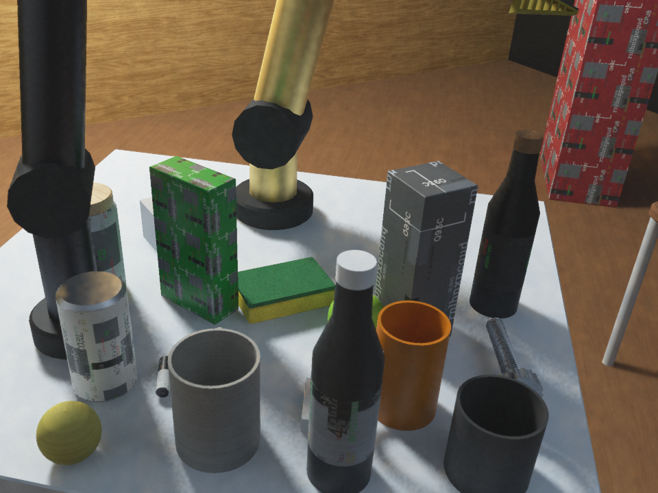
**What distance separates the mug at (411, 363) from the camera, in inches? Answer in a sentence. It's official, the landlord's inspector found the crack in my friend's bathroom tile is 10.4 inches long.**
Relative to the camera, the mug at (411, 363) sits at a depth of 25 inches.

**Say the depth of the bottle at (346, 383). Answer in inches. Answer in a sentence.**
Along the camera's viewing axis, the bottle at (346, 383) is 21.2 inches out.

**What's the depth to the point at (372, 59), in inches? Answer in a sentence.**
The range from the camera to the point at (372, 59) is 146.9 inches.

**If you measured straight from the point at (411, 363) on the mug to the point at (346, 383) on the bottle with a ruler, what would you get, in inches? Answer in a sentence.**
Between the point at (411, 363) on the mug and the point at (346, 383) on the bottle, the distance is 4.6 inches.

